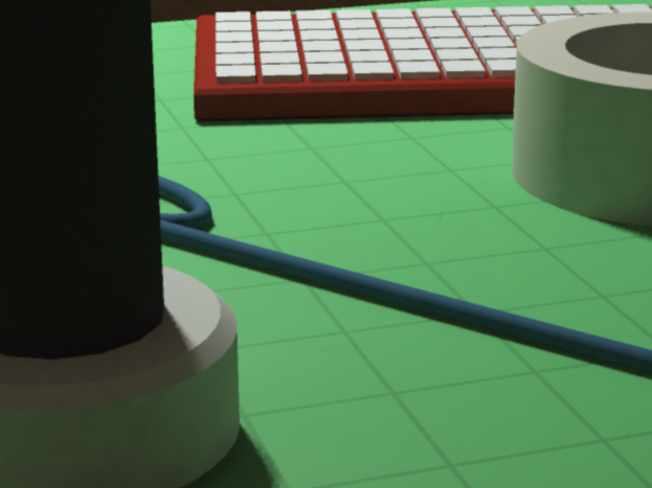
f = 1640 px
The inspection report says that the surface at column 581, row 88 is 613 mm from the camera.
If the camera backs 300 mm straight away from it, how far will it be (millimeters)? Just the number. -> 913
